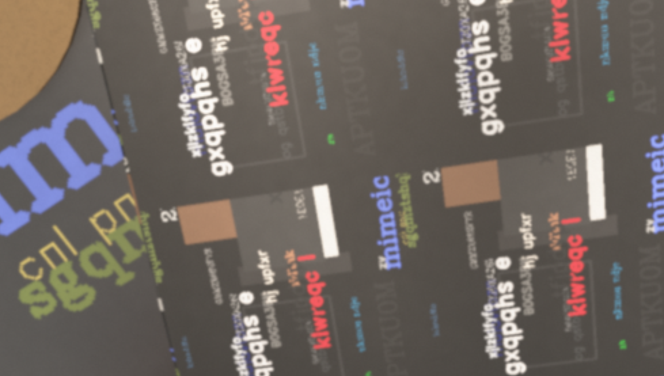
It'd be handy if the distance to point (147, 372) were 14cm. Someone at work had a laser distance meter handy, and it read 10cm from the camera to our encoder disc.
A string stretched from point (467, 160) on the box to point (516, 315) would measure 4cm.
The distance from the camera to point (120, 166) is 25cm.
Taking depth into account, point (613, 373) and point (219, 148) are 10cm apart.
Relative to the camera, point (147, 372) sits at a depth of 27cm.
